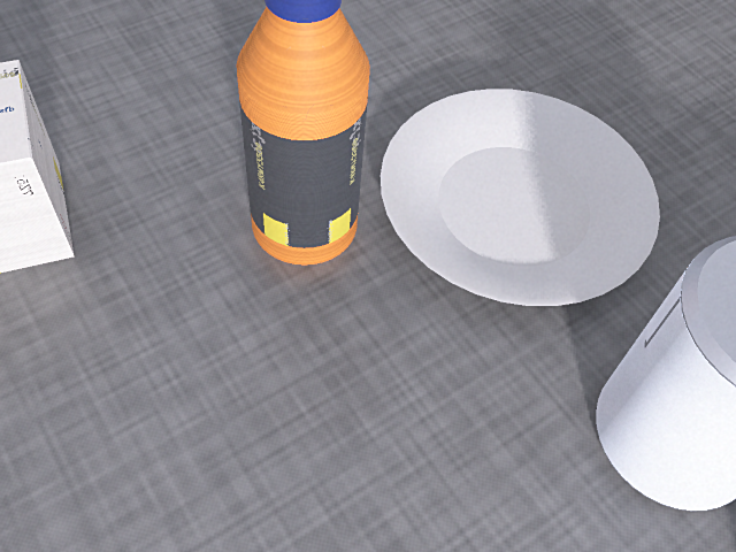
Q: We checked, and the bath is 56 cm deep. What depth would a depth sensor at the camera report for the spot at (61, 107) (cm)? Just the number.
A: 45.9
